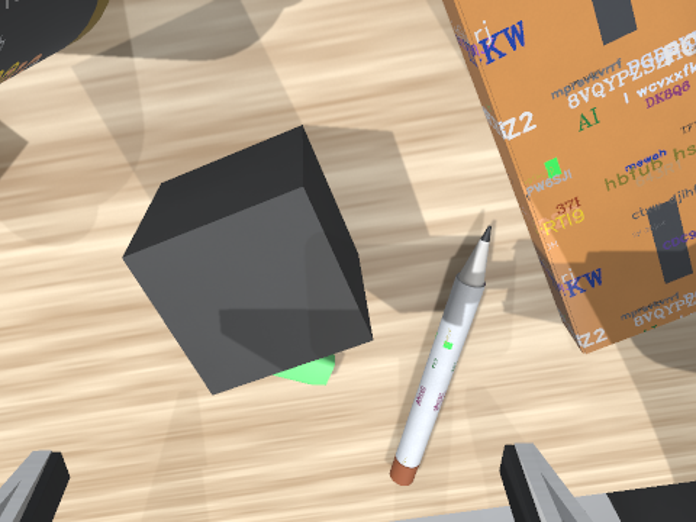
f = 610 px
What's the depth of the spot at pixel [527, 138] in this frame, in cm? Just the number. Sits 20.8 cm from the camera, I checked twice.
20.8

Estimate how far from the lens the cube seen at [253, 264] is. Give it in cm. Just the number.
18.4

